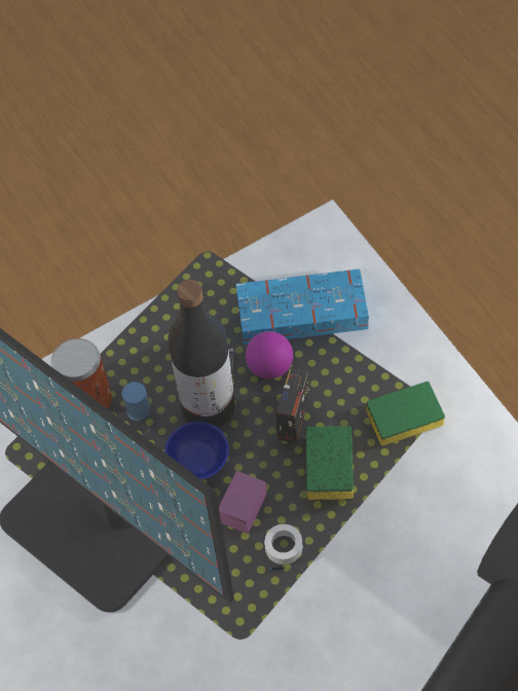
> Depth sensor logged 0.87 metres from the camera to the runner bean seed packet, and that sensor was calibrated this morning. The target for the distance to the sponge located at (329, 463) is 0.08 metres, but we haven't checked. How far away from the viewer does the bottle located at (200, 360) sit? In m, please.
1.79 metres
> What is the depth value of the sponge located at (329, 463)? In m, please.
1.88 metres
